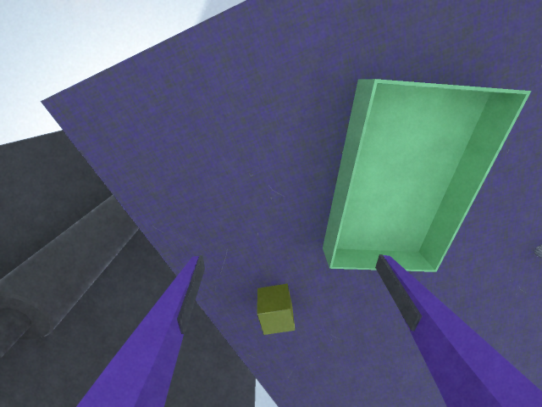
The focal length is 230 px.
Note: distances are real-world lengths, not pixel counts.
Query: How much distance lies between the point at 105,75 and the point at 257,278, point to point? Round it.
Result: I get 0.26 m.
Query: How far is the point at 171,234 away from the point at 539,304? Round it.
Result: About 0.52 m apart.
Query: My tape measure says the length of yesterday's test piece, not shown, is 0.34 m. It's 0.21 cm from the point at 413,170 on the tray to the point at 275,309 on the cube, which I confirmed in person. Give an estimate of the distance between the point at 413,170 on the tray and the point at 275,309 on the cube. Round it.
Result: I think there's been a mix-up: it looks like 0.21 m, not 0.21 cm.
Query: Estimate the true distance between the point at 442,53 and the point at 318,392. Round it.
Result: 0.54 m or so.
